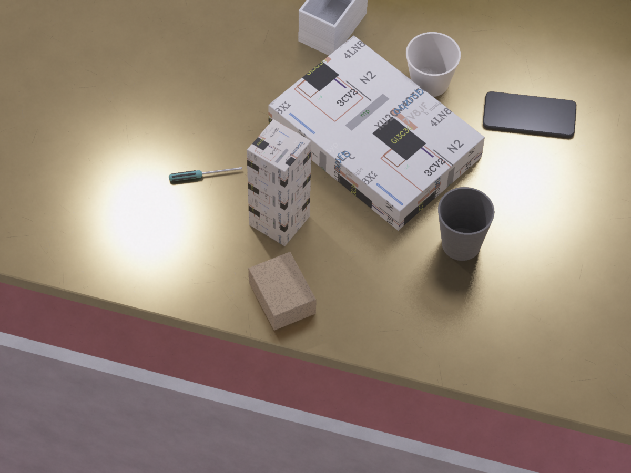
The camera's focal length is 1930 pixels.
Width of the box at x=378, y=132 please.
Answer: 0.21 m
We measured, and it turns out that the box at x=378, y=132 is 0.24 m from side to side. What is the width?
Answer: 0.24 m
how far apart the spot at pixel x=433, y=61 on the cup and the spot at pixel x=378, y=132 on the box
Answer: 0.23 m
